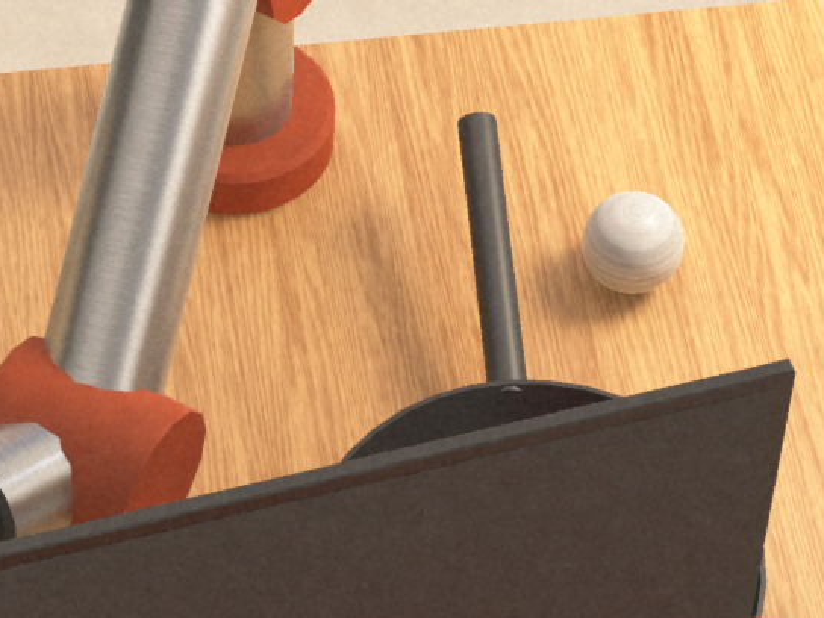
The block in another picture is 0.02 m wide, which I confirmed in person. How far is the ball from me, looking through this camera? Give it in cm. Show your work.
True size ≈ 5.6 cm
Edges: (582, 242), (683, 242)
Apparent size = 683 − 582 = 101 px
Focal length ≈ 4370 px
Distance from the camera = focal length × true size ÷ apparent size = 4370 × 5.6 ÷ 101 = 242.3 cm
